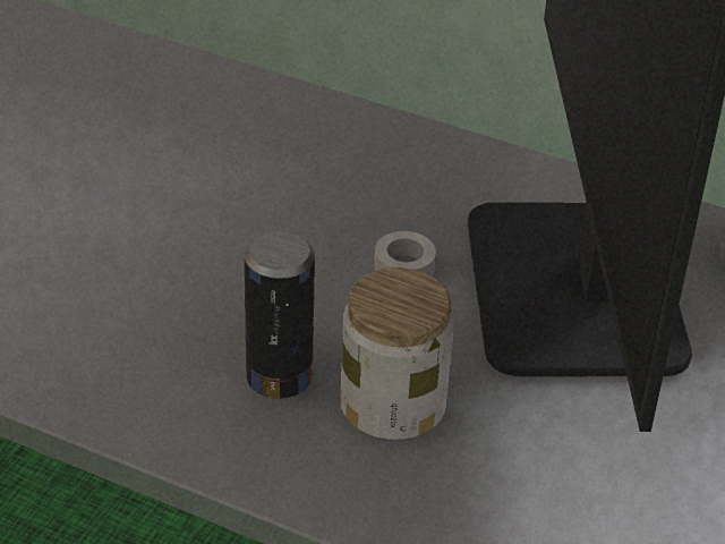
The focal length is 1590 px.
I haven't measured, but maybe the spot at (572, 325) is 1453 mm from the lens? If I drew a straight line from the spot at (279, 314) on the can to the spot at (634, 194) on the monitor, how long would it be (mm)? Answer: approximately 279 mm
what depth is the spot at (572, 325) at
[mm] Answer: approximately 1322 mm
